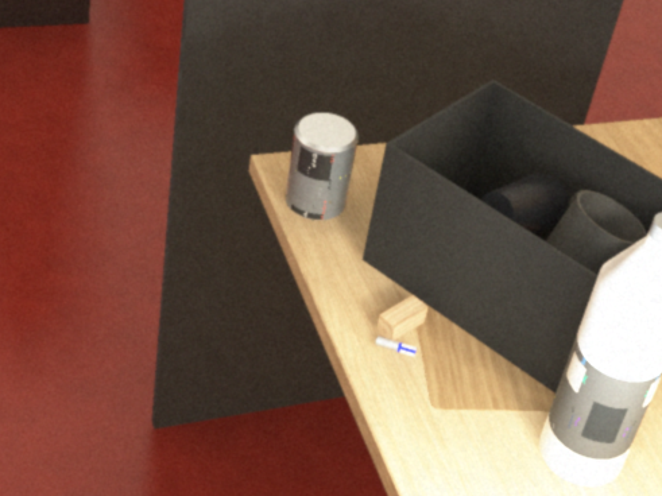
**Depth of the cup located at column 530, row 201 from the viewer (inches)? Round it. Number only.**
55

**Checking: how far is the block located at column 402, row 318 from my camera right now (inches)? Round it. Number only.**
55

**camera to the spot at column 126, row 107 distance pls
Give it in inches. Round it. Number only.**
122

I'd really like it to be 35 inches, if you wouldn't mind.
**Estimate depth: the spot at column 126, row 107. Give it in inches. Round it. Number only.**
122

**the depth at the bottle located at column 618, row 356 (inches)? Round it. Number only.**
46

